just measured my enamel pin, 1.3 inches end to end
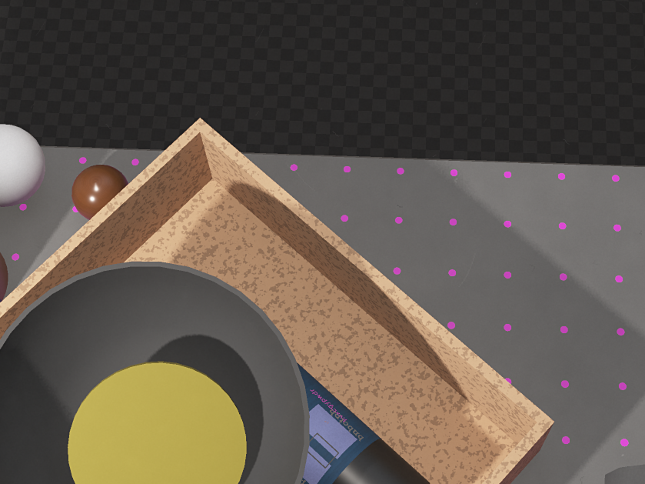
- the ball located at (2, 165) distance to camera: 34.5 inches
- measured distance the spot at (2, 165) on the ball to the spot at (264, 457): 10.6 inches
